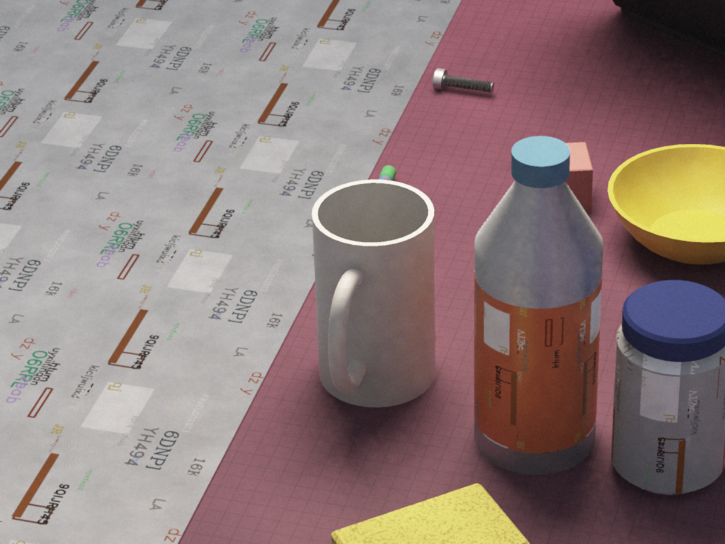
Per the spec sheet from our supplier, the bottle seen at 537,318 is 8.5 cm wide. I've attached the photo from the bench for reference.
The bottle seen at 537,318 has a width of 8.5 cm.
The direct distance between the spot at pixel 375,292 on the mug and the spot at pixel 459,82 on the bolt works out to 47 cm.
